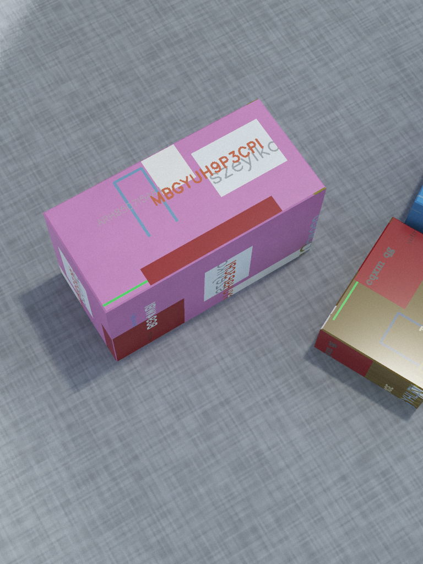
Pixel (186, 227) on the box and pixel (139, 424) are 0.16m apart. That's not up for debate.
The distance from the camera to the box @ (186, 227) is 0.68m.
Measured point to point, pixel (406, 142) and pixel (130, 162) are 0.24m apart.
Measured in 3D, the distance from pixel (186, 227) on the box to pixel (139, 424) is 0.16m.
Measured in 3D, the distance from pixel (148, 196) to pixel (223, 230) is 0.06m.
